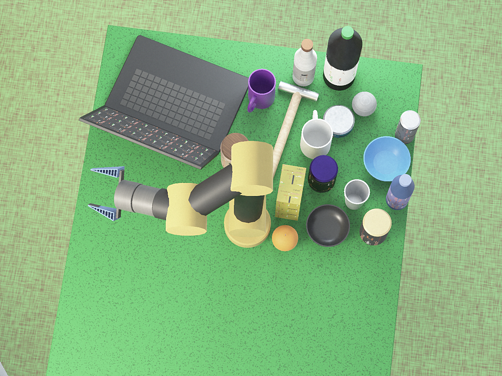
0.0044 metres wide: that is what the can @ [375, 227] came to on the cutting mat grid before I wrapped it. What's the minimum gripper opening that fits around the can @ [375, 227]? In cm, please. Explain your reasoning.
0.0044 metres can't be right, so I'll go by the picture.
Depth ~ 325.9 cm
Edges: (362, 221), (388, 232)
Apparent size = sqrt((388 - 362)**2 + (232 - 221)**2) = 28 px
Focal length ~ 1280 px
Actual size = depth * apparent size / focal length = 325.9 * 28 / 1280 = 7.1 cm
